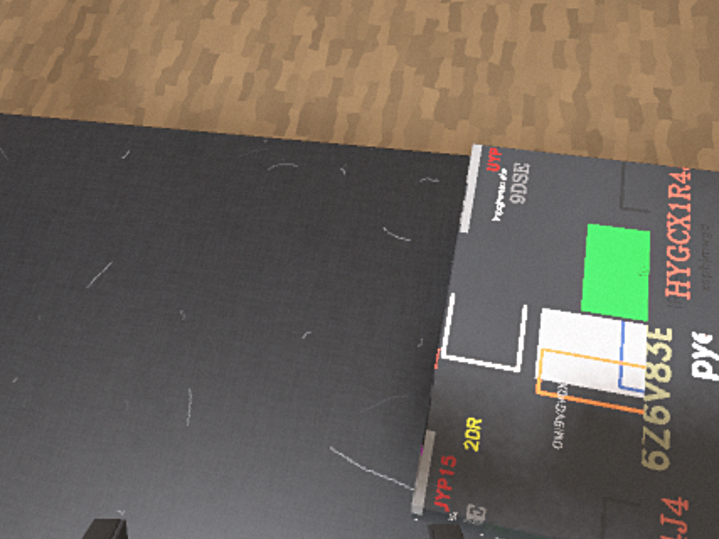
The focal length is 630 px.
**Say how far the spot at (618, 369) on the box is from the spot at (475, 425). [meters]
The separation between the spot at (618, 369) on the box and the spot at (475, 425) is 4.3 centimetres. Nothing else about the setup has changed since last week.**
0.043 m

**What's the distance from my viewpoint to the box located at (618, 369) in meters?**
That's 0.179 m.

